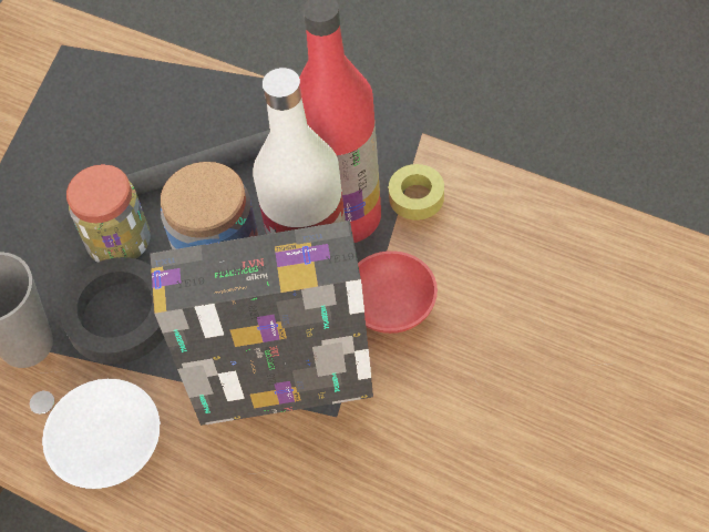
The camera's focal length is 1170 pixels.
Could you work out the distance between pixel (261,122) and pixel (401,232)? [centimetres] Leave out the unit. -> 21.5
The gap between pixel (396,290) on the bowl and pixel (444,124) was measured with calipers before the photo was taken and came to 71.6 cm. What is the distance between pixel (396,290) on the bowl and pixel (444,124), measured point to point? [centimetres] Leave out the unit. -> 71.6
